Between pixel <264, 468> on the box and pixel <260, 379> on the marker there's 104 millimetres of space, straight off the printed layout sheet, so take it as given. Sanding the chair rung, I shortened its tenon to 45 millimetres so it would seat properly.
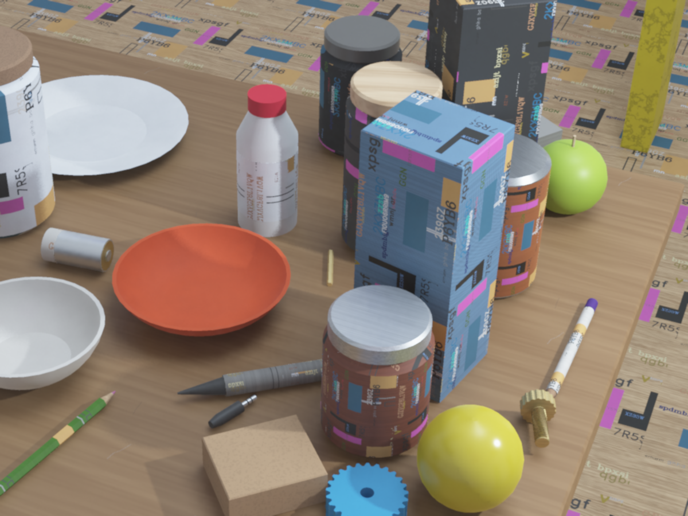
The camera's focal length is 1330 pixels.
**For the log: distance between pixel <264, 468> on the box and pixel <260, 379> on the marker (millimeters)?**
104 millimetres

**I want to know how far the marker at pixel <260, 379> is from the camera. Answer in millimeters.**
965 millimetres

